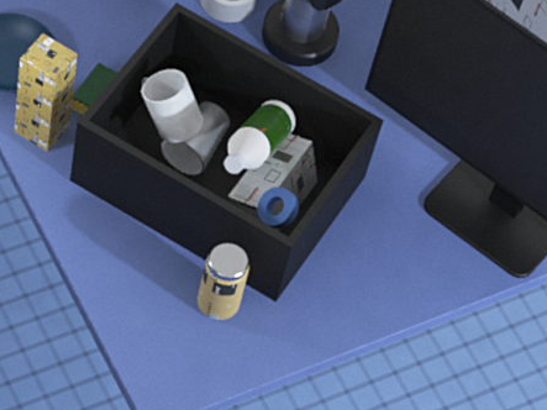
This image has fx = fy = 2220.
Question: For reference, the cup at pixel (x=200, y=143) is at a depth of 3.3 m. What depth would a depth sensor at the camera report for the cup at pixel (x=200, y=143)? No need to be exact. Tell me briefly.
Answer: Relative to the camera, the cup at pixel (x=200, y=143) sits at a depth of 3.3 m.

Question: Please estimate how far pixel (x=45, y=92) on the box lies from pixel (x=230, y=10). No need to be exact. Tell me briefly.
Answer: The segment joining pixel (x=45, y=92) on the box and pixel (x=230, y=10) has a length of 0.4 m.

